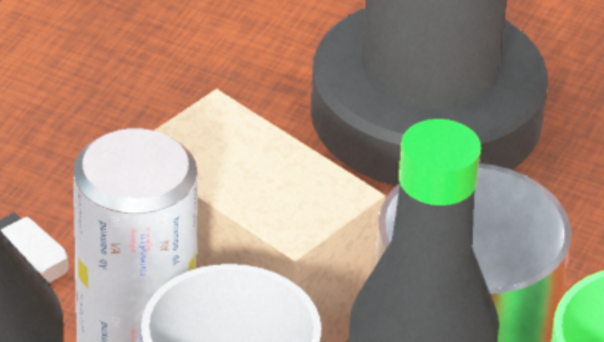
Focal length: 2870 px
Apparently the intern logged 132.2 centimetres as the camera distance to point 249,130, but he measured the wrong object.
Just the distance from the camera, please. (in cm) 132.5 centimetres
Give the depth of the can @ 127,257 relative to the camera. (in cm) 122.3 centimetres
